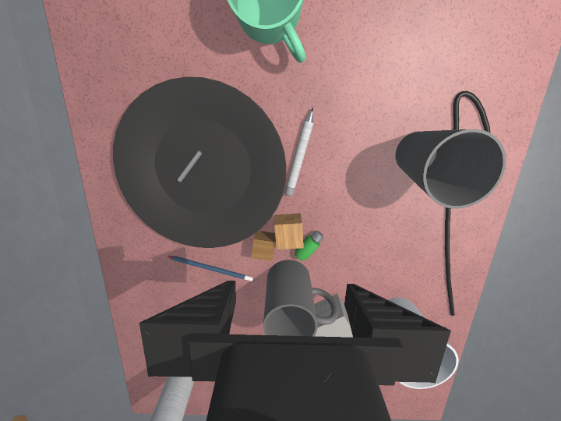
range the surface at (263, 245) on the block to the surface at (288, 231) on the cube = 4 cm
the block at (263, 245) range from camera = 42 cm
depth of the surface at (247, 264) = 47 cm
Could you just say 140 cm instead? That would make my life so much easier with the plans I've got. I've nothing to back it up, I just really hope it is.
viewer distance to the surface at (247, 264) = 47 cm
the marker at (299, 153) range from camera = 40 cm
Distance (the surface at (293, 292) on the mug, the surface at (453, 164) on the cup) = 26 cm
